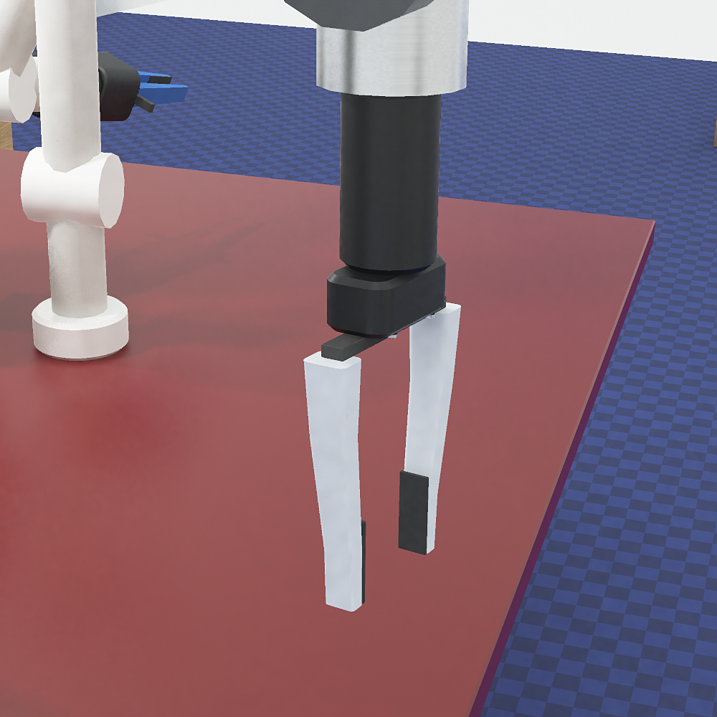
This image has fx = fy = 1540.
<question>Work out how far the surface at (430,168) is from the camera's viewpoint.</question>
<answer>64.6 centimetres</answer>
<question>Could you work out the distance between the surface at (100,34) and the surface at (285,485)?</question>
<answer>472.2 centimetres</answer>
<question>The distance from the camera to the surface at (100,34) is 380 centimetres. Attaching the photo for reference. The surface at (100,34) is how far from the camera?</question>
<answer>380 centimetres</answer>
